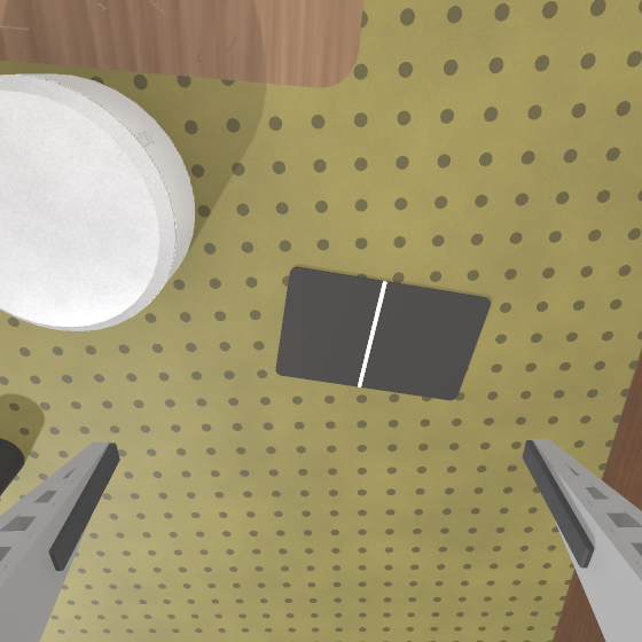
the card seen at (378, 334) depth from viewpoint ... 0.212 metres
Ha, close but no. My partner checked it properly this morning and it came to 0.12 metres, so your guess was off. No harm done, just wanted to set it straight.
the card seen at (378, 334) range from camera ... 0.12 metres
